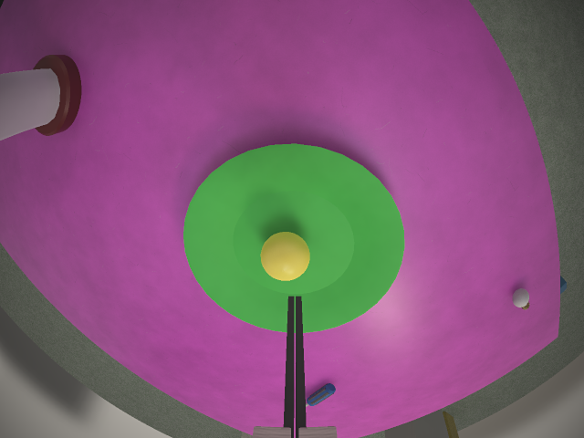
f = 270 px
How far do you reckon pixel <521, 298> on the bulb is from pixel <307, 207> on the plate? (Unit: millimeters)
It's about 313 millimeters.
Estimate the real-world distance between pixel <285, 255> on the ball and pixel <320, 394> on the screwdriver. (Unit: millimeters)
I'd say 298 millimeters.
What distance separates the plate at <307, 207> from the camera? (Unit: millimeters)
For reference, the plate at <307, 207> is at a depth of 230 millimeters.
Depth: 230 millimeters.
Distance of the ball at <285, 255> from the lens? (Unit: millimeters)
208 millimeters from the camera.
